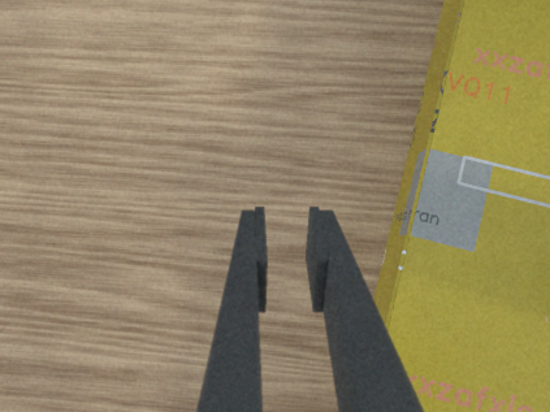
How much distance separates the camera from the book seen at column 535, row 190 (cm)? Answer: The z-distance from the camera to the book seen at column 535, row 190 is 18.6 cm.
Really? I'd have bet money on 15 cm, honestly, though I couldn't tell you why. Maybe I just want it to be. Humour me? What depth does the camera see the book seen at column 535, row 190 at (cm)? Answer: The distance from the camera to the book seen at column 535, row 190 is 18.6 cm.
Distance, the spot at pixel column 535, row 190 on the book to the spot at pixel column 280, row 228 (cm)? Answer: Measured in 3D, the distance from the spot at pixel column 535, row 190 on the book to the spot at pixel column 280, row 228 is 8.2 cm.
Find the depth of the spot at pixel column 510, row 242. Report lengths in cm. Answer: Along the camera's viewing axis, the spot at pixel column 510, row 242 is 18.5 cm out.
